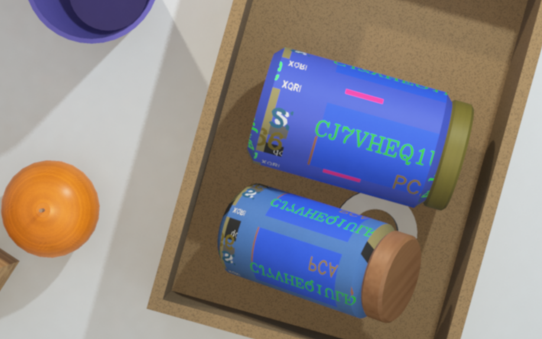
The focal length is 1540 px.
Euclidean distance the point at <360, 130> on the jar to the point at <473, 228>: 0.103 m
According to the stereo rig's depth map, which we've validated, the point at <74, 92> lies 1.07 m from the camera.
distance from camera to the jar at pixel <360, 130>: 0.984 m
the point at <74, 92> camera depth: 1.07 m
